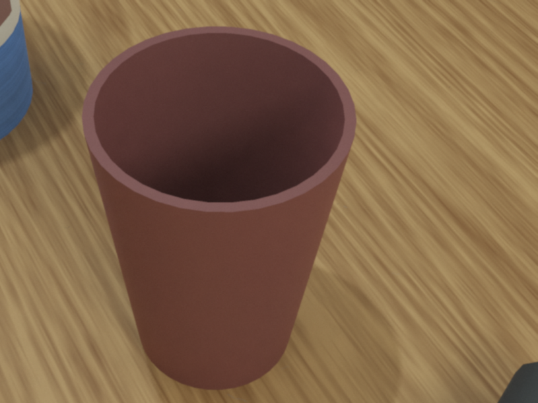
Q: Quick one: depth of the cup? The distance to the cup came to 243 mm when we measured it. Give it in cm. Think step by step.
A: Depth = 24.3 cm (from the question)
There's nothing to calculate: the depth is 24.3 cm.
